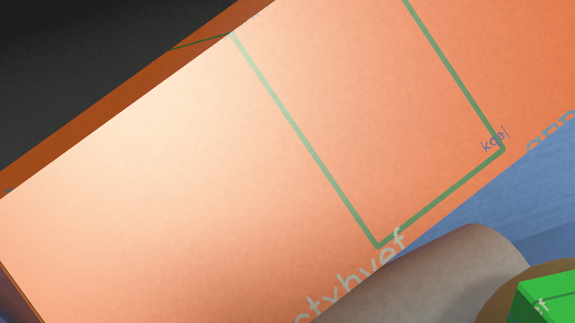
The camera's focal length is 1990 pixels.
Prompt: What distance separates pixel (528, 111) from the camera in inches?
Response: 23.4 in

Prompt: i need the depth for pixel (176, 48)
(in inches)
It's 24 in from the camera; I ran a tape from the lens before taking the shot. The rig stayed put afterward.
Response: 24 in

